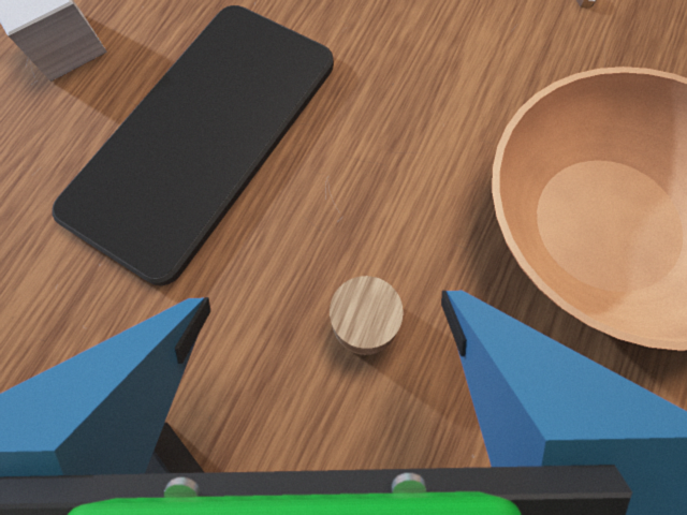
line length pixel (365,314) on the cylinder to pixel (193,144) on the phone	12.2 cm
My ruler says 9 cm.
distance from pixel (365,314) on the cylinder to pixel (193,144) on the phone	9 cm
